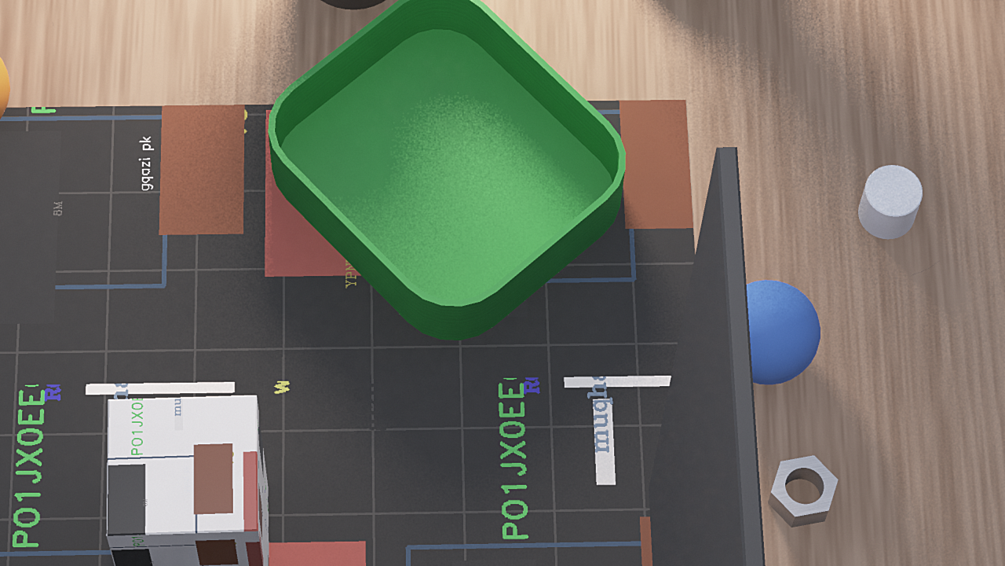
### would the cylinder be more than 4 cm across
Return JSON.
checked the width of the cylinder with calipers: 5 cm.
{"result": true}

